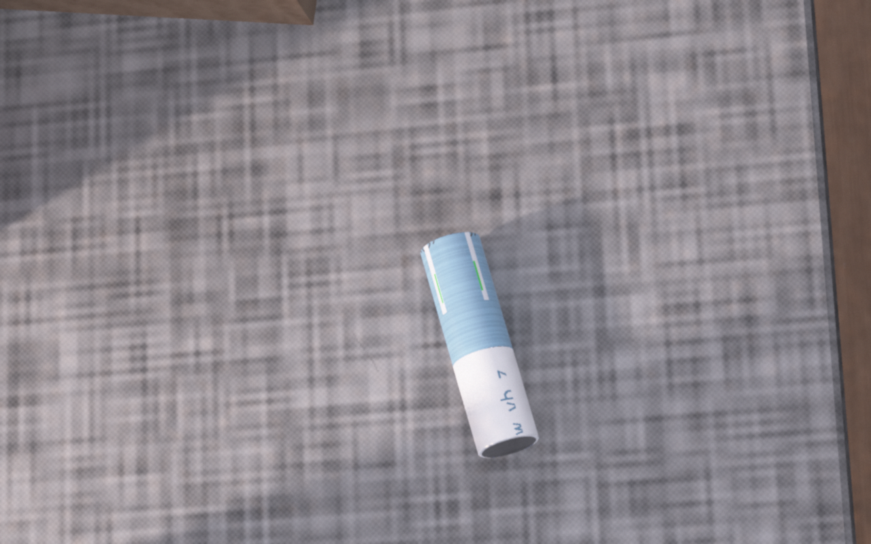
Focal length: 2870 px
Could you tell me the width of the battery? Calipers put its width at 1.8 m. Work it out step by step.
1.8 m can't be right, so I'll go by the picture.
Depth ≈ 83.7 cm
Endpoints: (449, 353), (508, 336)
Size in the image = √((508 − 449)² + (353 − 336)²) = 61 px
Actual size = depth × size in the image ÷ focal length = 83.7 × 61 ÷ 2870 = 1.8 cm
